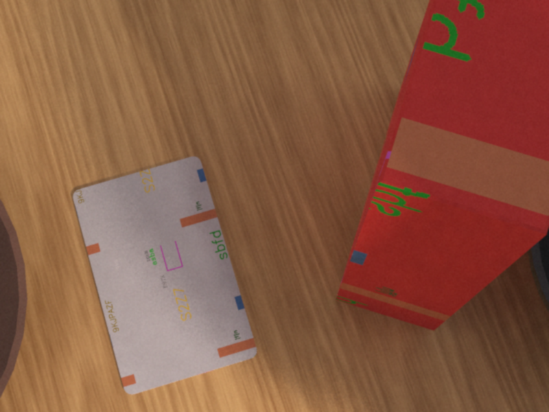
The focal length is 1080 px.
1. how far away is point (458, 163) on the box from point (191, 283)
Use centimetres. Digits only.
19.8
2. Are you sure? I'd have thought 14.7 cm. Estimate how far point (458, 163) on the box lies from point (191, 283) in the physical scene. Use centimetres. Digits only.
19.8
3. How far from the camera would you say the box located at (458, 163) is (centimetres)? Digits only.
25.3
